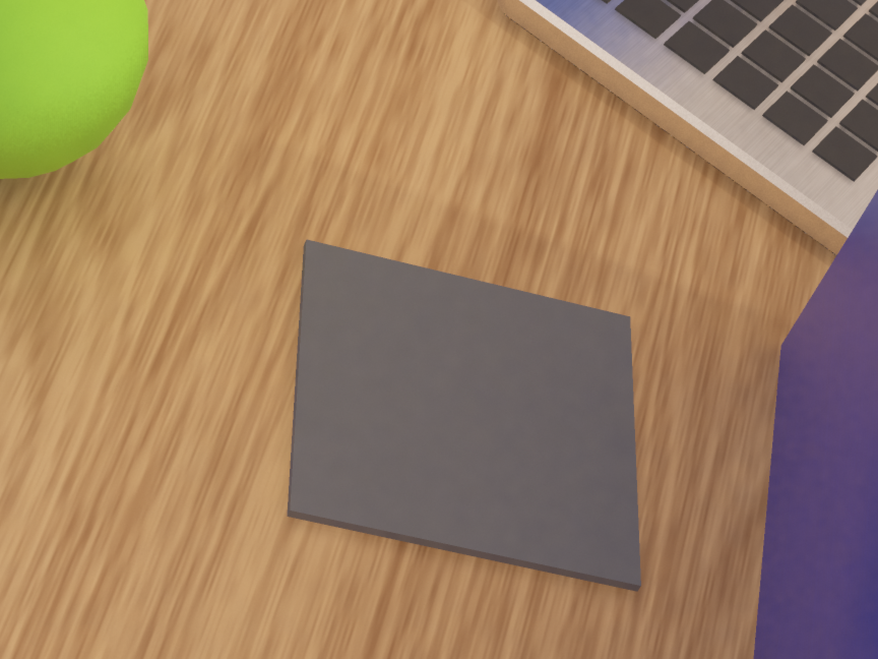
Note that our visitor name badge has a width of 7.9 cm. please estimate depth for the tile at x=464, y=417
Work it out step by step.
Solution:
Actual span ≈ 9.7 cm
Opposite edges: (296, 377), (635, 450)
Apparent span = √((635 − 296)² + (450 − 377)²) = 347 px
Focal length ≈ 3050 px
Distance from the camera = focal length × actual span / apparent span = 3050 × 9.7 / 347 = 85.3 cm
